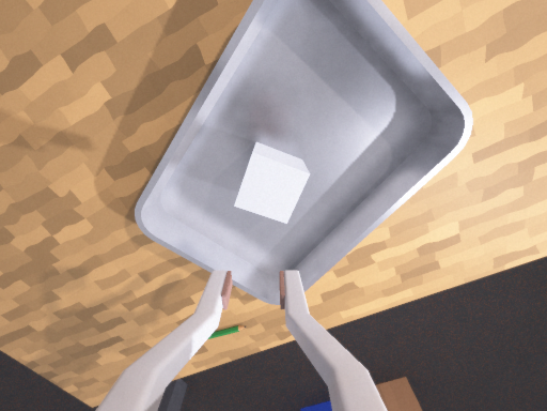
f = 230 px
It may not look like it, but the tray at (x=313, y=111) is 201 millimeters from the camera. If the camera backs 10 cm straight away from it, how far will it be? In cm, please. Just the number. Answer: 30.1
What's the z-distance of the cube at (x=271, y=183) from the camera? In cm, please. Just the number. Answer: 17.9
